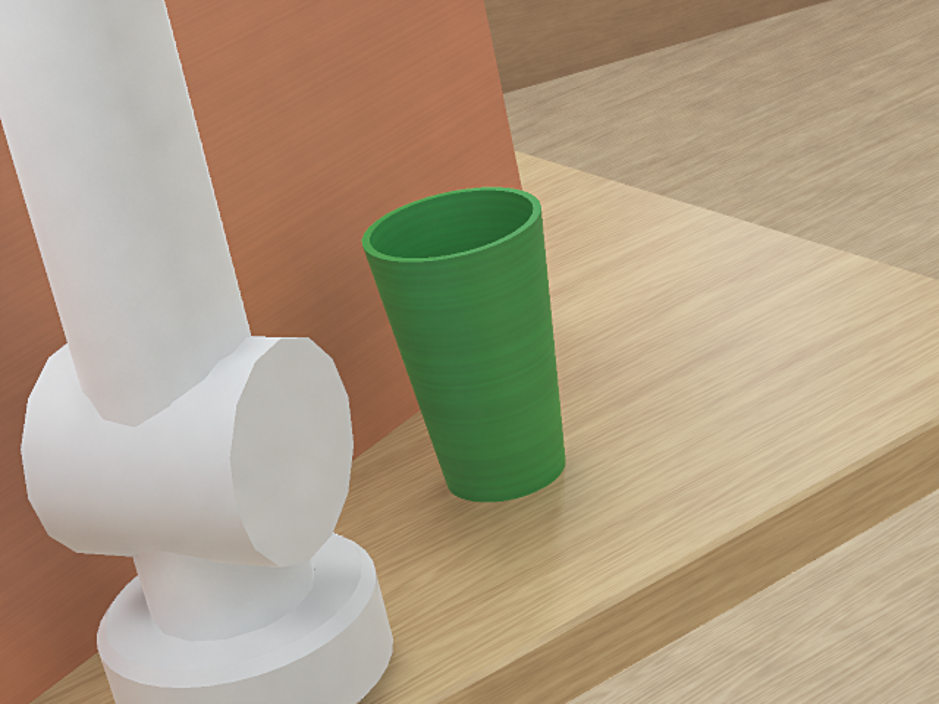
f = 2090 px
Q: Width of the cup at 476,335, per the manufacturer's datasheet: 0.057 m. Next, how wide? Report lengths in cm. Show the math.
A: Actual span = 5.7 cm (your figure)
So the width is 5.7 cm.
